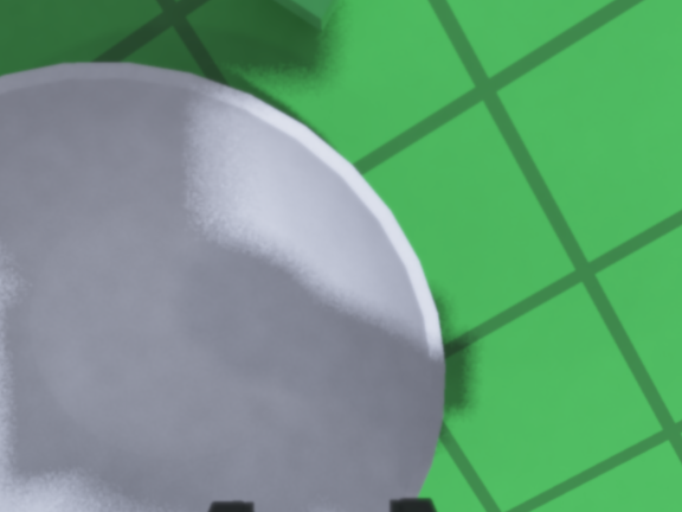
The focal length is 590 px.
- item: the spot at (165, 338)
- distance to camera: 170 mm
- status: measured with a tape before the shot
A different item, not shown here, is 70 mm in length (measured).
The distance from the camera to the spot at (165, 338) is 170 mm.
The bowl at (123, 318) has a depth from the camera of 168 mm.
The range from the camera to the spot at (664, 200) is 168 mm.
